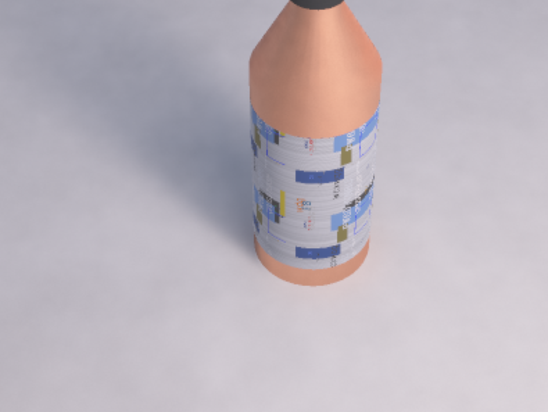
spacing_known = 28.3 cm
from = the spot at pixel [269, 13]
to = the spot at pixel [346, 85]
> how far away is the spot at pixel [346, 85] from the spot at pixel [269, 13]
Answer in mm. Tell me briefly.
Straight line: 283 millimeters.
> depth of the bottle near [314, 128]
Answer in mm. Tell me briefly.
608 millimeters from the camera.
